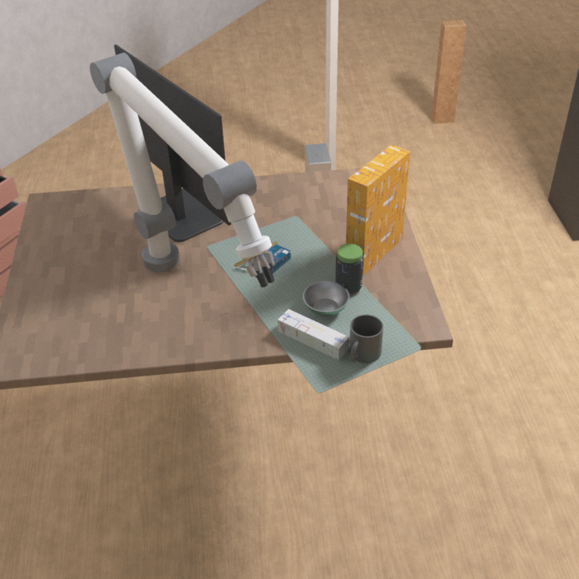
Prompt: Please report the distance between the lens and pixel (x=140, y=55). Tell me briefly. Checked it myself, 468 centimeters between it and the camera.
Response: I'll go with the given 468 centimeters.

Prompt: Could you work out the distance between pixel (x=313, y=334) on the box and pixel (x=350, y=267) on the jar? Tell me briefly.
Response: 21 centimeters

